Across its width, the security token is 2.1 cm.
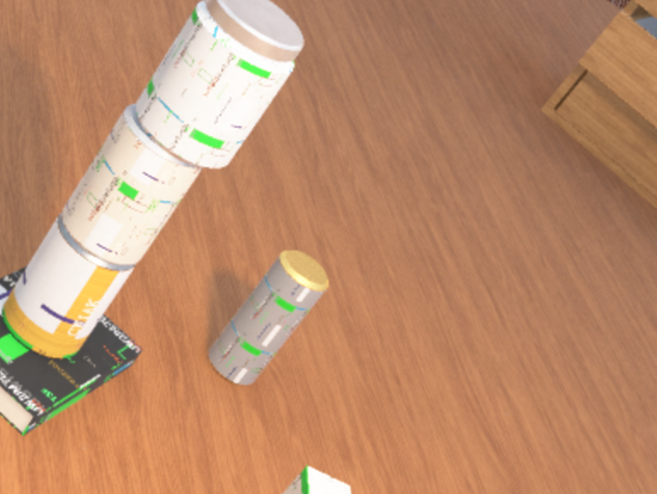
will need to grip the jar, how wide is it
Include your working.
Distance ~ 104.0 cm
Opposite edges: (172, 45), (265, 108)
Span in the image = sqrt((265 - 172)**2 + (108 - 45)**2) = 112 px
Focal length ~ 1430 px
Actual span = distance * span in the image / focal length = 104.0 * 112 / 1430 = 8.1 cm
